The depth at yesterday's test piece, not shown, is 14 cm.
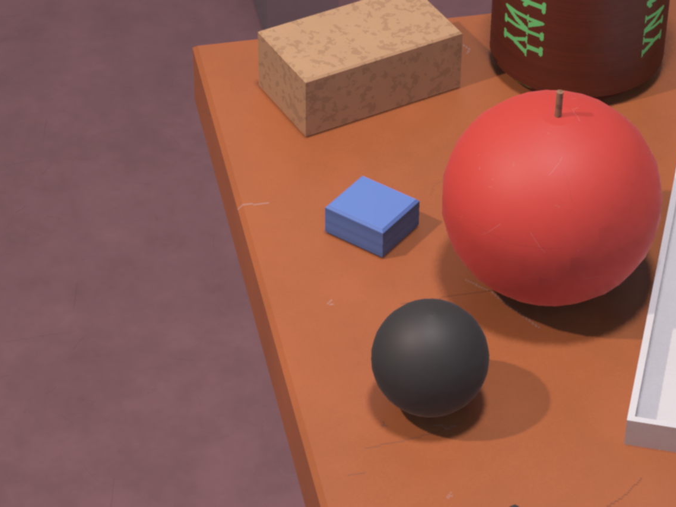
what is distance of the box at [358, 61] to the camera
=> around 91 cm
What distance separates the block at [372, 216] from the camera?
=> around 86 cm
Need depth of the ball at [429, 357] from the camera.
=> around 77 cm
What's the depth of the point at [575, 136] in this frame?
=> around 80 cm
